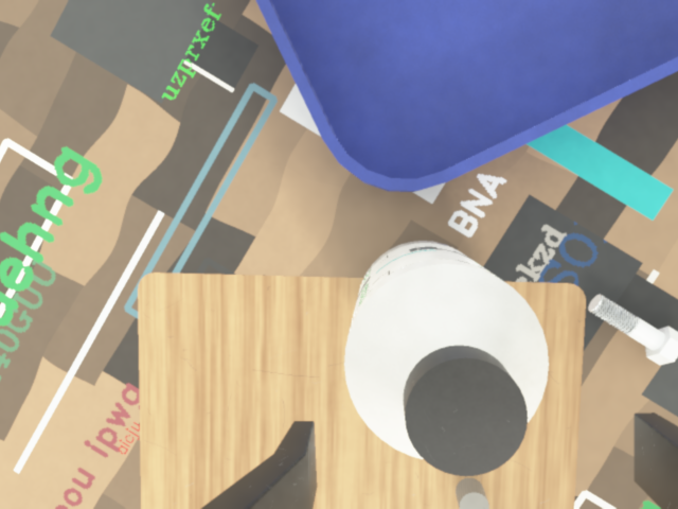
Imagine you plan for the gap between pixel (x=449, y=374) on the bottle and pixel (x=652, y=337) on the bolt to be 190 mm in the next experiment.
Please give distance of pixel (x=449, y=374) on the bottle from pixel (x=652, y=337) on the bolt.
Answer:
182 mm.
